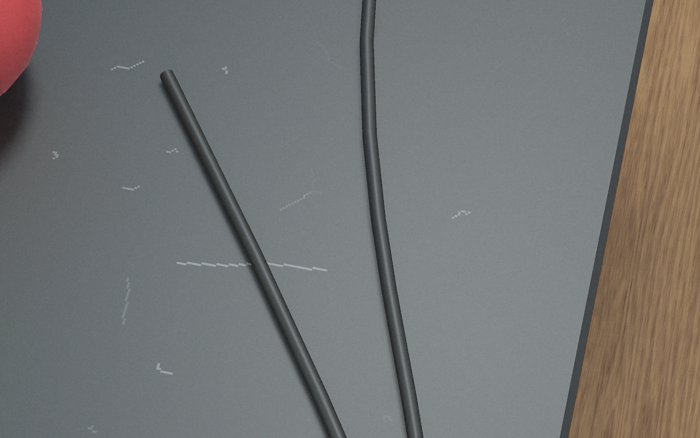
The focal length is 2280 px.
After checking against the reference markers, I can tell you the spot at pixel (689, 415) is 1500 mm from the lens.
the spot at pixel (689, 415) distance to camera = 1500 mm
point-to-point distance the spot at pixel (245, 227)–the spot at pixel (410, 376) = 69 mm
